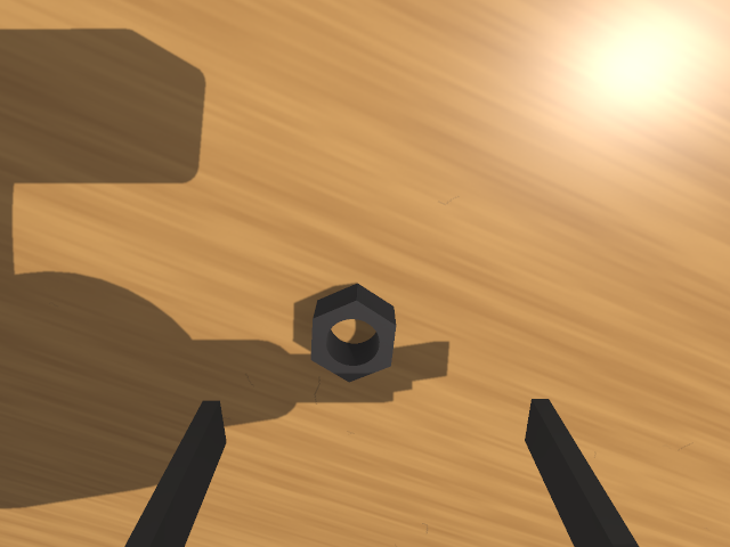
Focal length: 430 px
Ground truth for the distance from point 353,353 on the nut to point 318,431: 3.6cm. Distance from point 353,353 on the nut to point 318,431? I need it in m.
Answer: 0.036
